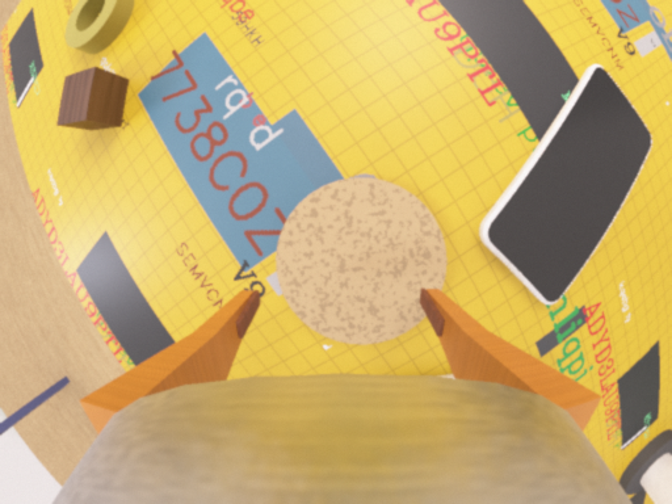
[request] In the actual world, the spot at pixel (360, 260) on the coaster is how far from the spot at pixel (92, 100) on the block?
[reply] 0.178 meters
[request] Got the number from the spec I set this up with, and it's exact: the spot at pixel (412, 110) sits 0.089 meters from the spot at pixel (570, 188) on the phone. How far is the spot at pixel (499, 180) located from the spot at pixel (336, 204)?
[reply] 0.08 meters
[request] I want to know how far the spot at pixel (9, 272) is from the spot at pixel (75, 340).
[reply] 0.764 meters
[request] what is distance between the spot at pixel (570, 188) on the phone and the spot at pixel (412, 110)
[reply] 0.089 meters
